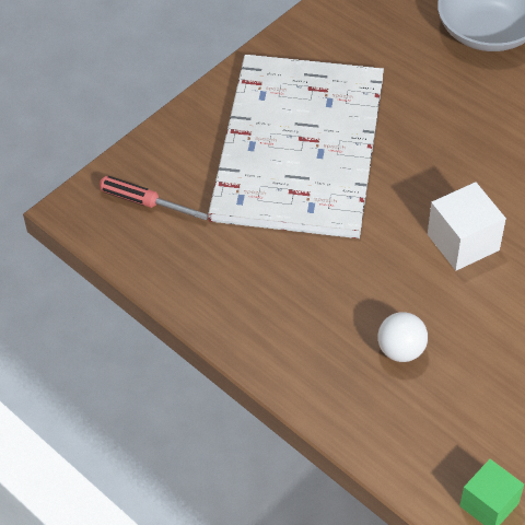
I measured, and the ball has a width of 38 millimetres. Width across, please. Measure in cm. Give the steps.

Actual span ≈ 3.8 cm, as given
No estimate is needed, so the answer is 3.8 cm.
